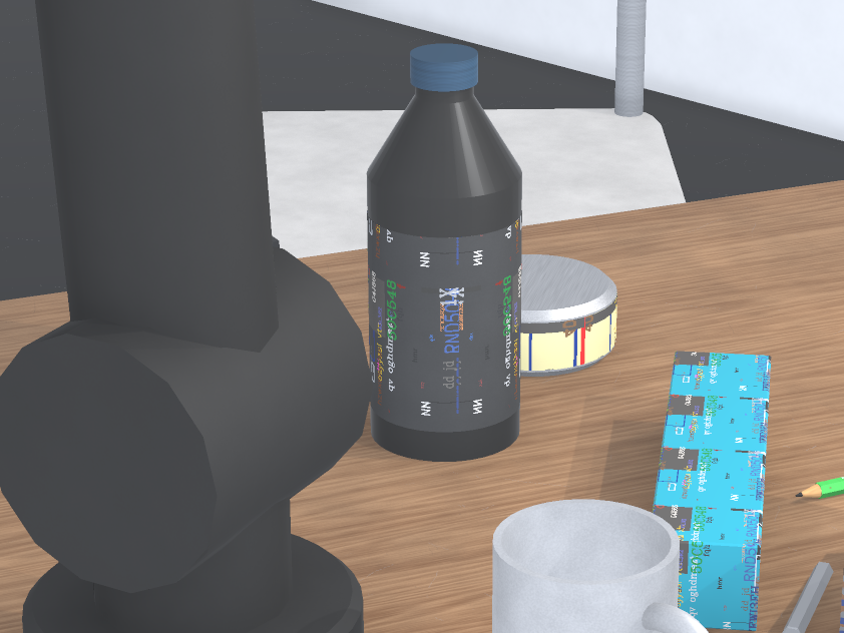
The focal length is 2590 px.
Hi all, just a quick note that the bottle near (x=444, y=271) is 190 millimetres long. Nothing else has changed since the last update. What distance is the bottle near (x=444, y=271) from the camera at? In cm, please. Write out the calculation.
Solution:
Actual size ≈ 19.0 cm (your figure)
Opposite edges: (444, 43), (444, 461)
Apparent size = 461 - 43 = 418 px
Depth = focal length · actual size / apparent size = 2590 · 19.0 / 418 = 117.7 cm
